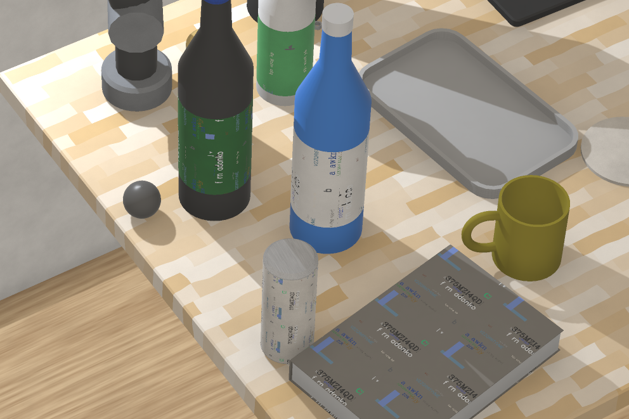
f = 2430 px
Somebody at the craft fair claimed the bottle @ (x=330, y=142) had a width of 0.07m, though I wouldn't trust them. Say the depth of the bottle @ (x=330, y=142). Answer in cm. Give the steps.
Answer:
True size ≈ 7.5 cm
Opposite edges: (293, 125), (369, 130)
Size in pixels = √((369 - 293)² + (130 - 125)²) = 76 px
Depth = focal length · true size / size in pixels = 2430 · 7.5 / 76 = 239.8 cm
